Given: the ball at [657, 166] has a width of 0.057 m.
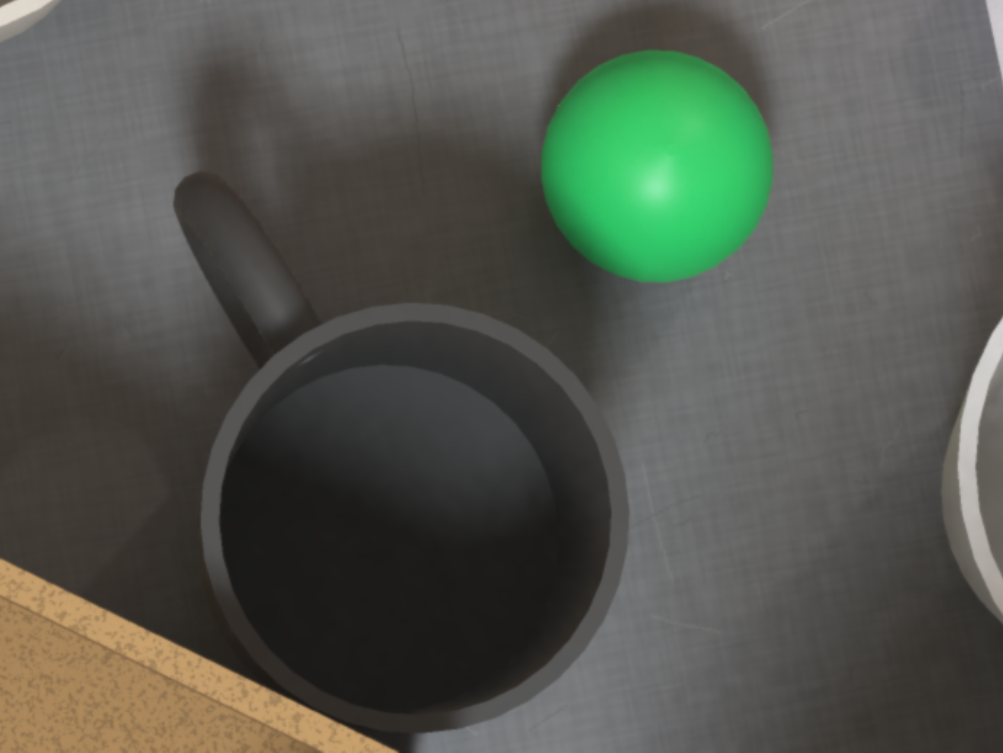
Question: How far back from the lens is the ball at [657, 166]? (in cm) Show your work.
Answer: Physical span ≈ 5.7 cm (given)
Opposite edges: (542, 166), (772, 166)
Span in pixels = 772 - 542 = 230 px
Focal length ≈ 3830 px
Distance from the camera = focal length * physical span / span in pixels = 3830 * 5.7 / 230 = 94.9 cm
